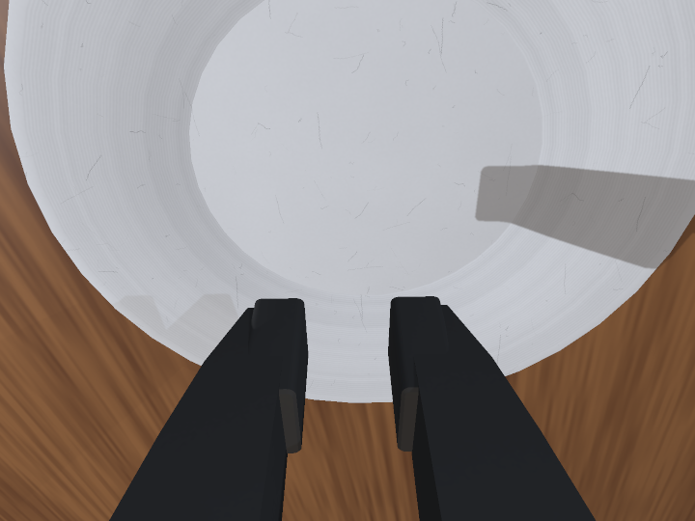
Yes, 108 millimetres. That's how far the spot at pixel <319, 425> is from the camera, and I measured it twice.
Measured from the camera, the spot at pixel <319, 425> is 108 millimetres away.
